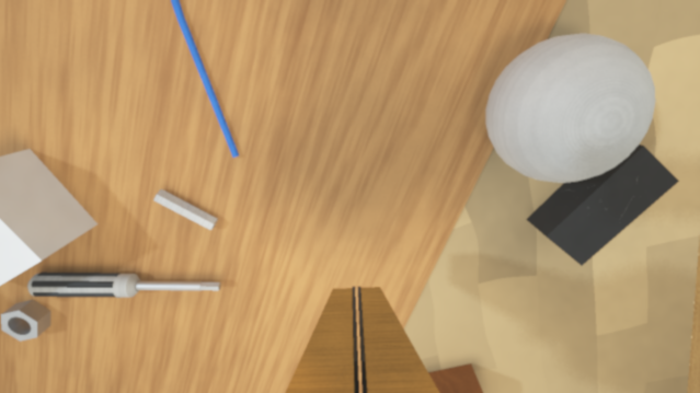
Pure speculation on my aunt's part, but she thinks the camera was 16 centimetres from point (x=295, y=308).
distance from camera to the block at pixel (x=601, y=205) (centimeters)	17
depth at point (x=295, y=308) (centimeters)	21
